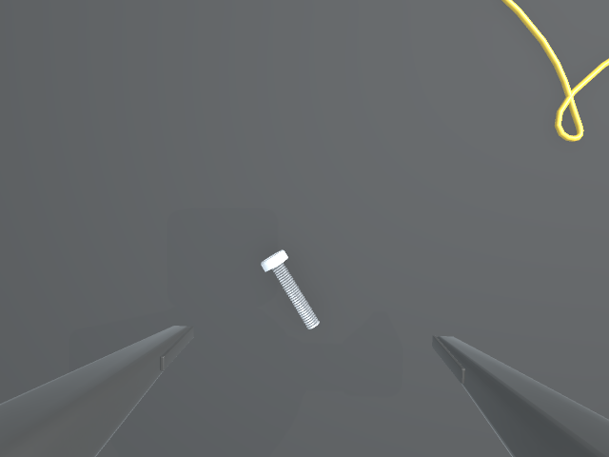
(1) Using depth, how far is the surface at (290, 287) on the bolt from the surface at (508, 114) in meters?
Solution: 0.161 m.
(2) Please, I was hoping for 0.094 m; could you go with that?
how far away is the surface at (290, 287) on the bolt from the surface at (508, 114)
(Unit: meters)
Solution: 0.161 m.
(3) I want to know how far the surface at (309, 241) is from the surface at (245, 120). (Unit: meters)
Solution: 0.078 m.
